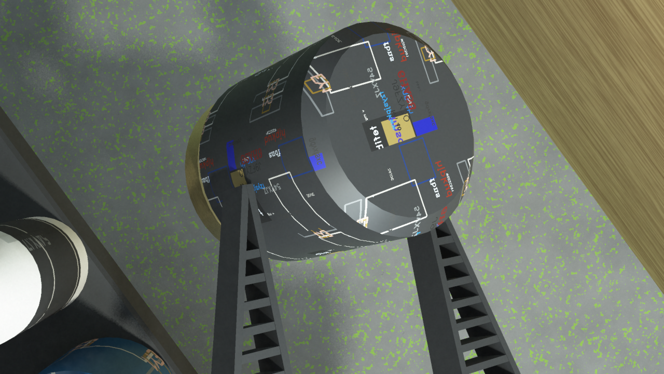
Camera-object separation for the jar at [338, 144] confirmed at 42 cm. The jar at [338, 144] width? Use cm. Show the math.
Depth = 42.0 cm (from the question)
Endpoints: (283, 59), (375, 244)
Span in pixels = √((375 - 283)² + (244 - 59)²) = 207 px
Focal length ≈ 1030 px
Actual span = depth · span in pixels / focal length = 42.0 · 207 / 1030 = 8.4 cm
